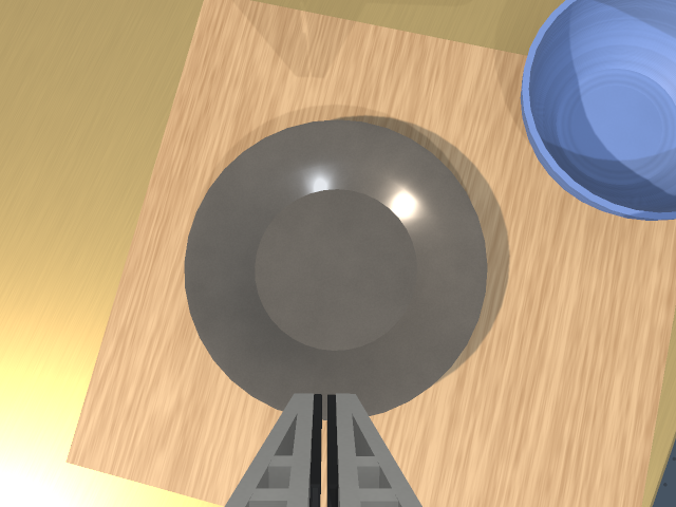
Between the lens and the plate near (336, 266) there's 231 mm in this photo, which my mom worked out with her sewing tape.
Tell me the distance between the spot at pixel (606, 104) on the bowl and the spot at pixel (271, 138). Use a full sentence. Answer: Between the spot at pixel (606, 104) on the bowl and the spot at pixel (271, 138), the distance is 125 mm.
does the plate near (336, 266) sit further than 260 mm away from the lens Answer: no
